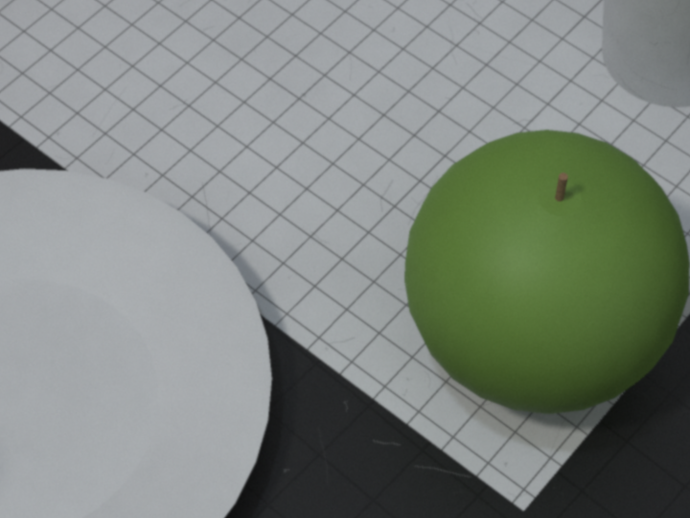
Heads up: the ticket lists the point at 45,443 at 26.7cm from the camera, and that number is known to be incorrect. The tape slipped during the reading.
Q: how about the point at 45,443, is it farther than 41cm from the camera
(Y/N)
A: Y
